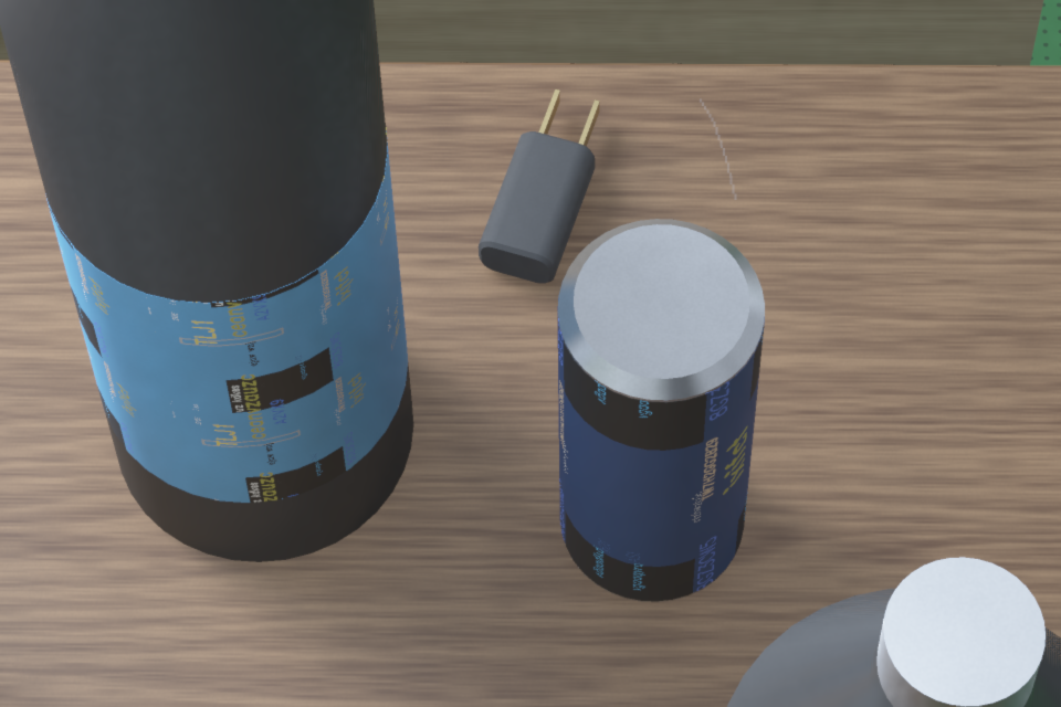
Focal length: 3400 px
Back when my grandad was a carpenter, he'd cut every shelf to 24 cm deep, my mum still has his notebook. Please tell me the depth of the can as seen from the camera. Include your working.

Real size ≈ 5.2 cm
Opposite edges: (558, 410), (755, 410)
Size in the image = 755 − 558 = 197 px
Depth = focal length × real size ÷ size in the image = 3400 × 5.2 ÷ 197 = 89.7 cm
